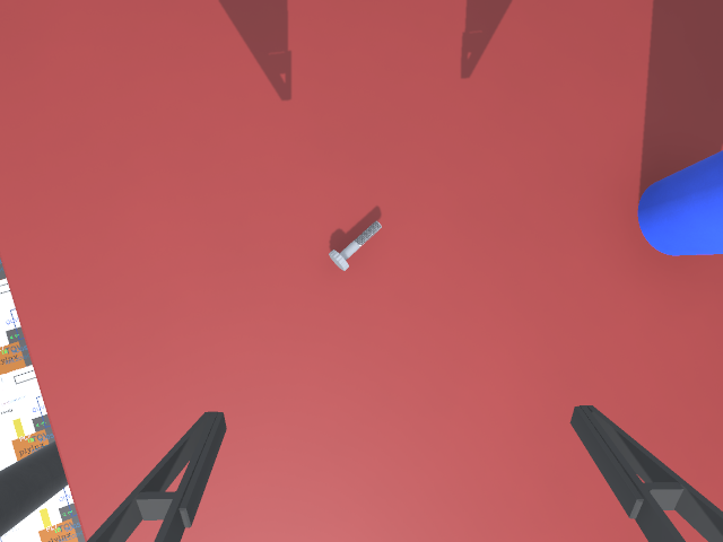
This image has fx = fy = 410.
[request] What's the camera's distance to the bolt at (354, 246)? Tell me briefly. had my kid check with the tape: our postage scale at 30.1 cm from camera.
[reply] It's roughly 21 cm from the lens.
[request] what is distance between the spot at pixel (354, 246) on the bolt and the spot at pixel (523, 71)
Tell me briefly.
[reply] About 15 cm.
